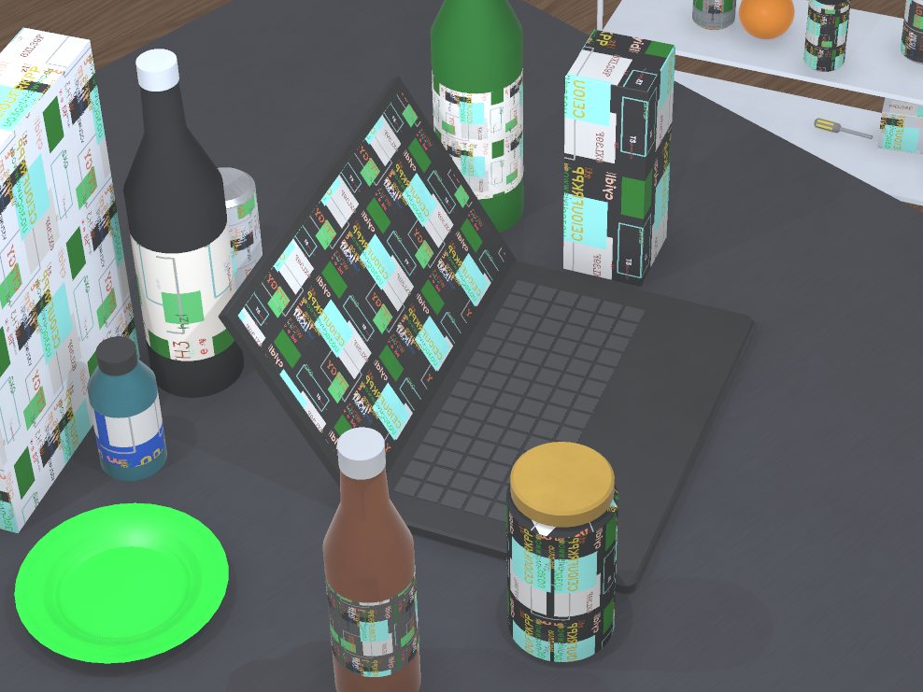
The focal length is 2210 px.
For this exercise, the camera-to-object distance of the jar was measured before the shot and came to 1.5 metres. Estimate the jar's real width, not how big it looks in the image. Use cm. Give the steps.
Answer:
Distance from the camera ≈ 150.0 cm (as stated)
Opposite edges: (507, 551), (616, 551)
Span in the image = 616 - 507 = 109 px
Actual span = distance from the camera * span in the image / focal length = 150.0 * 109 / 2210 = 7.4 cm
